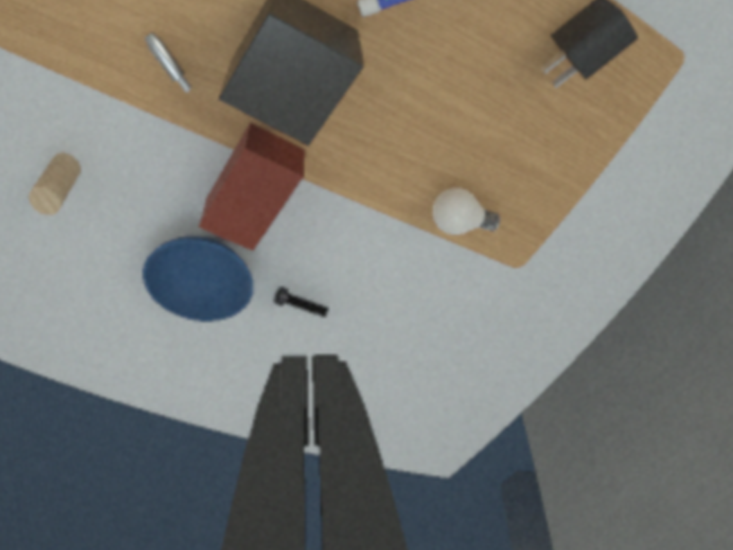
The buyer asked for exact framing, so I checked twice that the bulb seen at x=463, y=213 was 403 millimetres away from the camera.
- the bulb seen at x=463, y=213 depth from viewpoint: 403 millimetres.
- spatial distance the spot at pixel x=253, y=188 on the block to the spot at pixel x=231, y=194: 16 millimetres.
